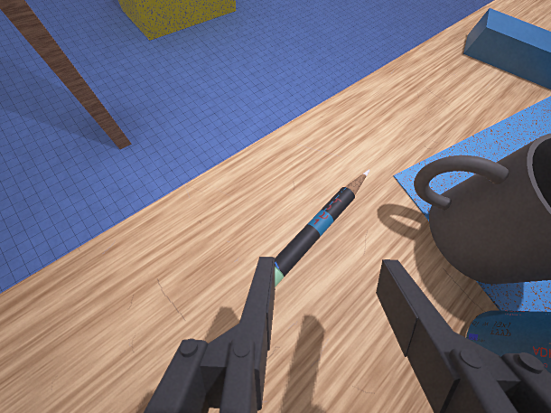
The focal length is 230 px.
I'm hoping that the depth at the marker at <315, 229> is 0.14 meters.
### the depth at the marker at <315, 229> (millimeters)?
167

